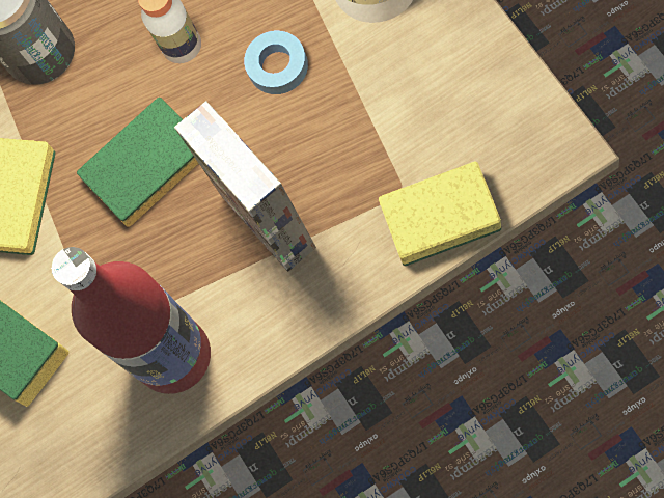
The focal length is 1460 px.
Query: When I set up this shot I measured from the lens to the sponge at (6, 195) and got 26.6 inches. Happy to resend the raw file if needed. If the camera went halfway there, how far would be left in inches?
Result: 13.3 inches
